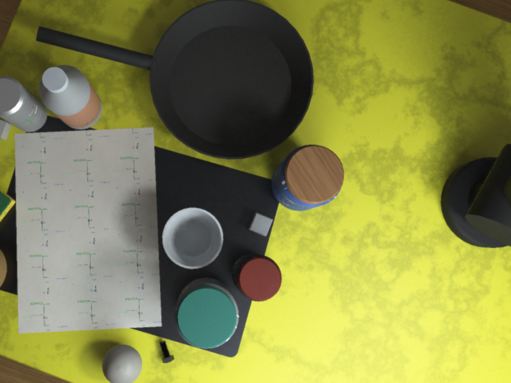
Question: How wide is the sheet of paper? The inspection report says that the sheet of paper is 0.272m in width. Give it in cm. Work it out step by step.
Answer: Real span = 27.2 cm (your figure)
So the width is 27.2 cm.
